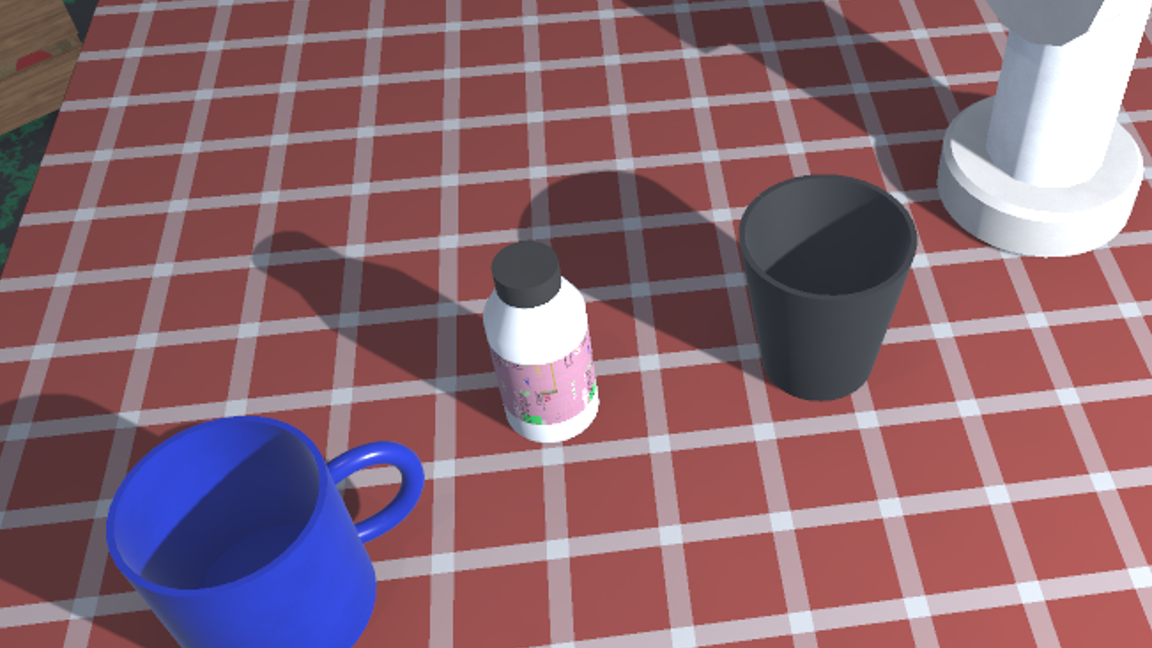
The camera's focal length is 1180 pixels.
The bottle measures 4.6 cm across.
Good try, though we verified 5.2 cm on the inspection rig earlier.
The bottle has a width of 5.2 cm.
